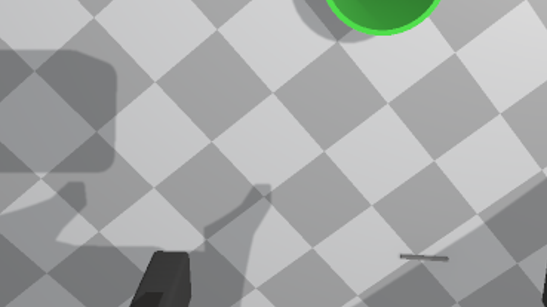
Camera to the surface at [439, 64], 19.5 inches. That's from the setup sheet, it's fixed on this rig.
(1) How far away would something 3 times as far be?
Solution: 58.5 inches.
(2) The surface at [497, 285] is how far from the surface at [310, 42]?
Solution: Around 9.9 inches.
